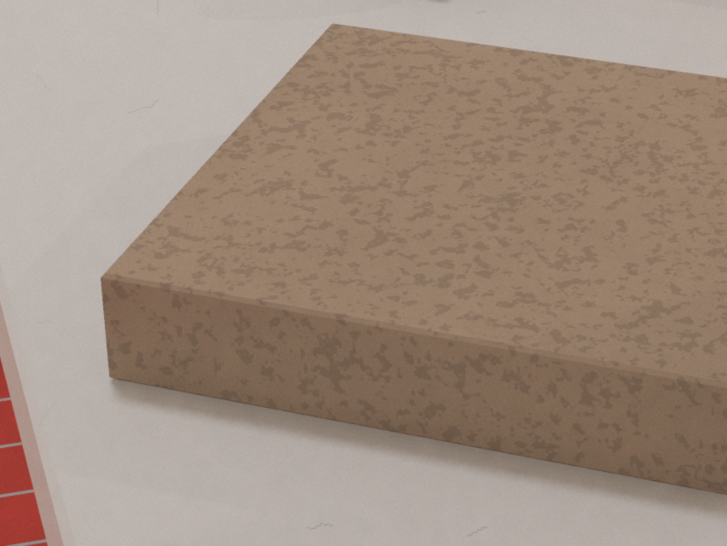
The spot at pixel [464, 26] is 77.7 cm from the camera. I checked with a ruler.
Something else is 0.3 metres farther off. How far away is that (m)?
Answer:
1.077 metres
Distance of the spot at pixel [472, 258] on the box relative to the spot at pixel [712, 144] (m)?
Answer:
approx. 0.076 metres
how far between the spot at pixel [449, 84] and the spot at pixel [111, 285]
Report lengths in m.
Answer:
approx. 0.117 metres
